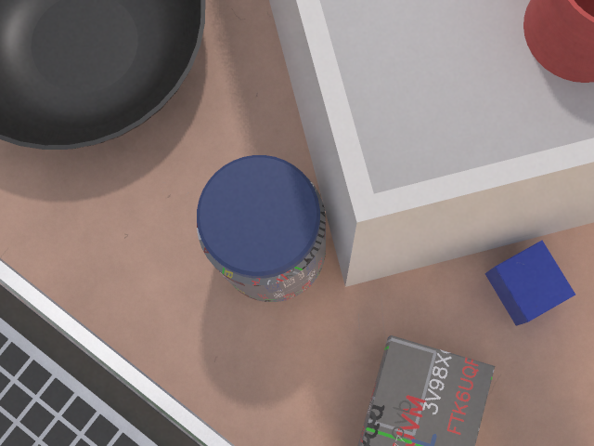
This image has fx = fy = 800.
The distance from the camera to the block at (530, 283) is 504 millimetres.
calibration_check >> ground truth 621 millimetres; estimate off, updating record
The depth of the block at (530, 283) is 621 millimetres.
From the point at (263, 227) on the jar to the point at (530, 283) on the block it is 229 millimetres.
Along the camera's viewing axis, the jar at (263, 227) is 532 millimetres out.
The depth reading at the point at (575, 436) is 637 millimetres.
